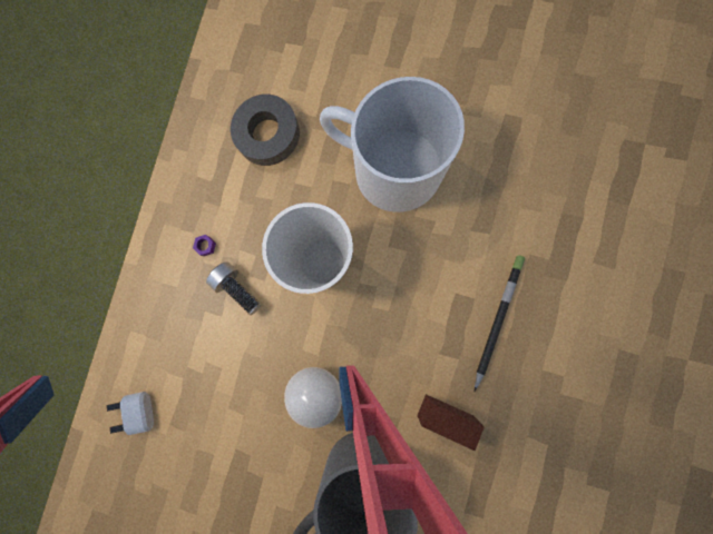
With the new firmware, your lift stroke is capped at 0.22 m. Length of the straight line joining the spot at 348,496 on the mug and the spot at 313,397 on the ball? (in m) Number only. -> 0.11
